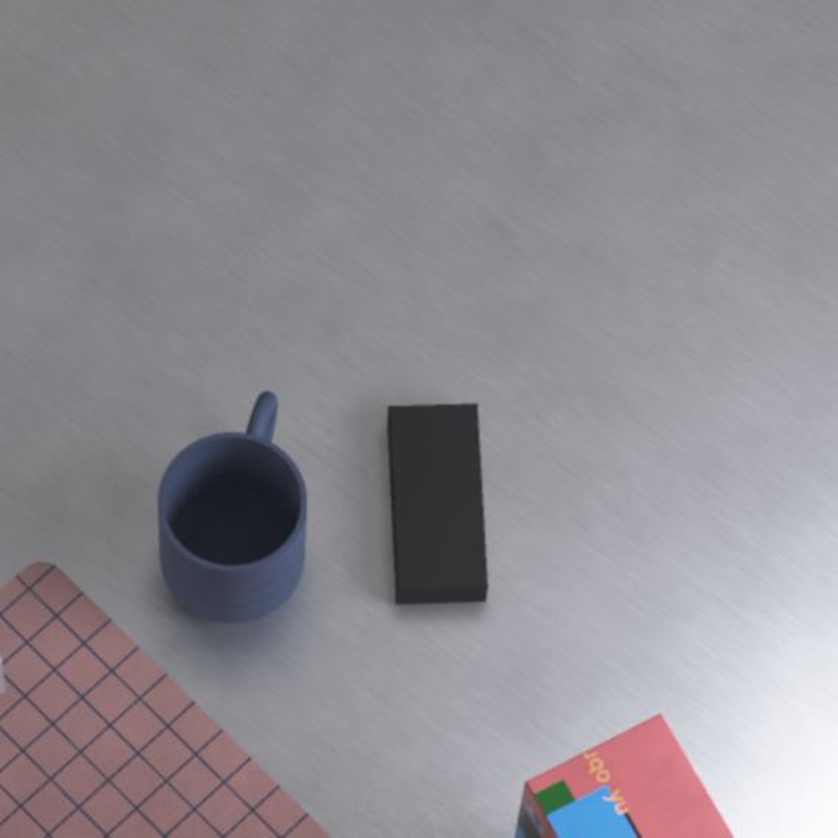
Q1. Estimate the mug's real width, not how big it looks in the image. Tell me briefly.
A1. Around 0.07 metres across.

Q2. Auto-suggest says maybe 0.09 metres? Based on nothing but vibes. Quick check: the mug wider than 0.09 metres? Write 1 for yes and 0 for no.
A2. 0

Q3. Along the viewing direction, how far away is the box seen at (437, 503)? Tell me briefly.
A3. I'd say 2.37 metres.

